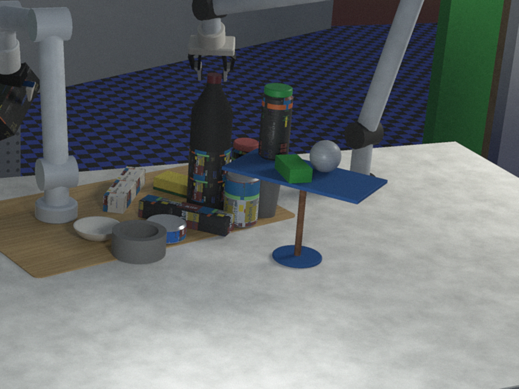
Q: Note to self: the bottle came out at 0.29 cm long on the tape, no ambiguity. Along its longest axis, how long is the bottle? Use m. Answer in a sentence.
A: 0.29 cm can't be right. It looks like about 0.29m.
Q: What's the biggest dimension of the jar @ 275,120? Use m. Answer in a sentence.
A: It's 0.15m long.
